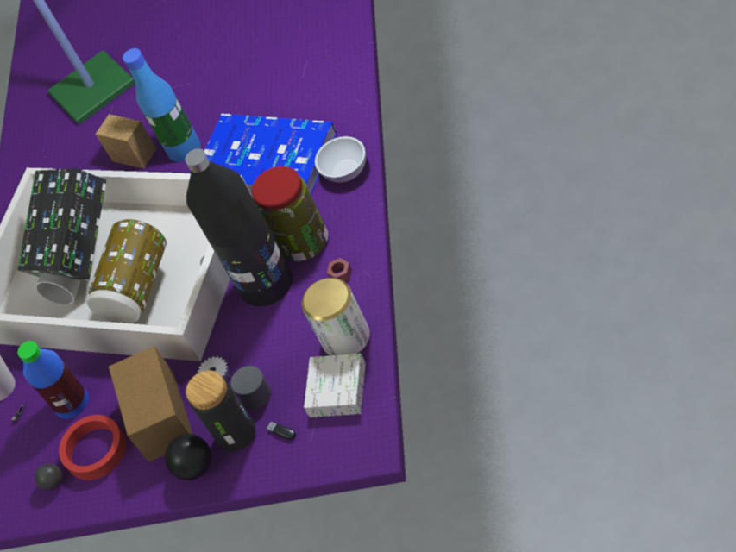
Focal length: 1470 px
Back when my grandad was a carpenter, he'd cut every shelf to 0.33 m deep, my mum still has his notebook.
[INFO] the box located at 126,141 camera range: 2.45 m
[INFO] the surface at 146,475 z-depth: 2.14 m
